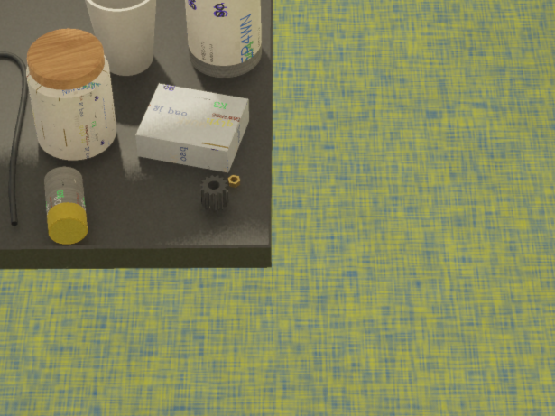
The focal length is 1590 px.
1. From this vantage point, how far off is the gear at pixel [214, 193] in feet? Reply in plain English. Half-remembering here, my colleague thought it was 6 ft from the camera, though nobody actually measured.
It's roughly 4.5 ft from the lens.
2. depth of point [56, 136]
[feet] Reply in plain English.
Its depth is about 4.6 ft.
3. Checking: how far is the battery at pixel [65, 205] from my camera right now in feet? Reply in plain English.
Estimated at 4.4 ft.
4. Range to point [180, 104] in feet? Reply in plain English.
Somewhere near 4.7 ft.
